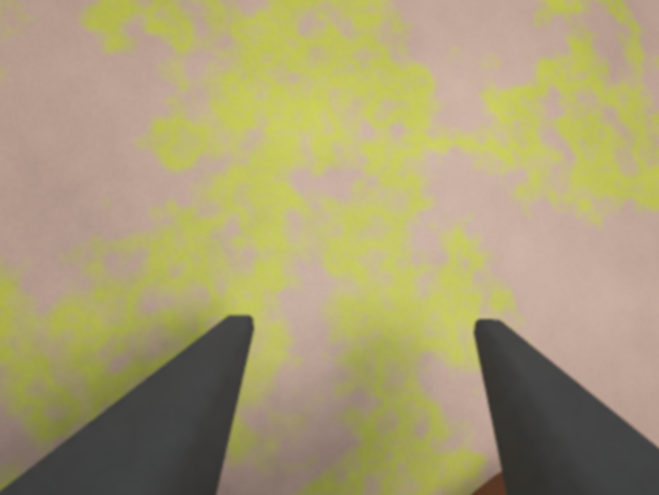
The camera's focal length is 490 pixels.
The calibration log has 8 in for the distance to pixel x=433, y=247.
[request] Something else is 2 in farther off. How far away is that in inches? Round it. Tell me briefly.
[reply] It works out to 10 in.
